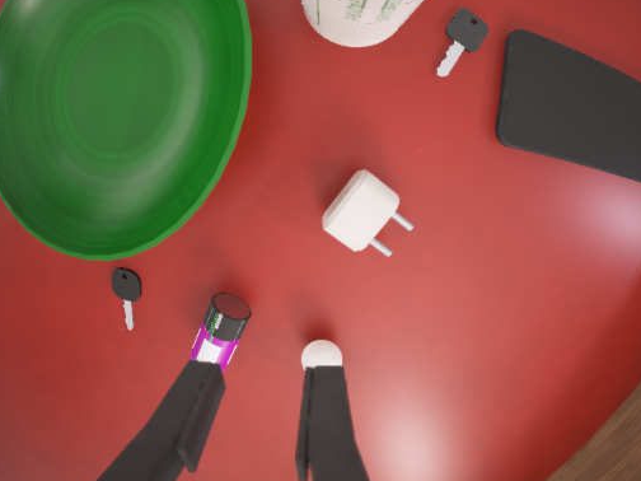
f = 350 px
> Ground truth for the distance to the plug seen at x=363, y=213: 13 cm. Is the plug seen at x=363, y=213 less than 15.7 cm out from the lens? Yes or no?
yes
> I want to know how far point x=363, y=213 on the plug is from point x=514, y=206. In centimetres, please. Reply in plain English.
It comes to 7.7 cm.
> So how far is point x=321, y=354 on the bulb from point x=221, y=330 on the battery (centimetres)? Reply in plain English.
I get 4.5 cm.
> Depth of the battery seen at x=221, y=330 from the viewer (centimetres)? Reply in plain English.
14.6 cm from the camera.
